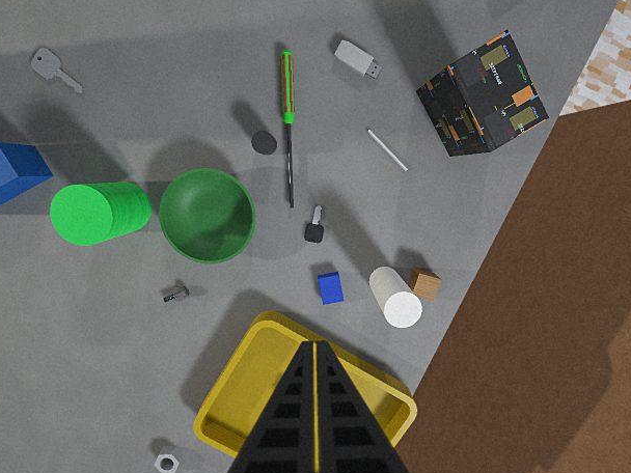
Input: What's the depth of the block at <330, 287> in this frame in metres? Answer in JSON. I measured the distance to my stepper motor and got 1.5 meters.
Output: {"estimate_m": 0.391}
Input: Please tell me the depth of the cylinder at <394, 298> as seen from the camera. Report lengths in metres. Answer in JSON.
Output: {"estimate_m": 0.317}
